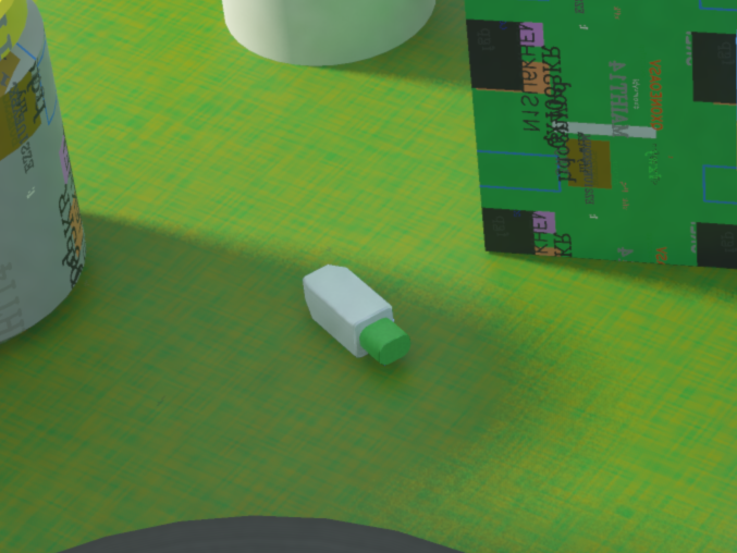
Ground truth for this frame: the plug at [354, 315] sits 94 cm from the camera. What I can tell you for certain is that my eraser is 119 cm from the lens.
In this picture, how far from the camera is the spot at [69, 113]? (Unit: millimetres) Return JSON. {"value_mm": 1059}
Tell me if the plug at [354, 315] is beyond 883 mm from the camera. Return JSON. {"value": true}
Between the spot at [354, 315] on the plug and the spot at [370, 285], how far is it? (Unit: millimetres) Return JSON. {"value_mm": 35}
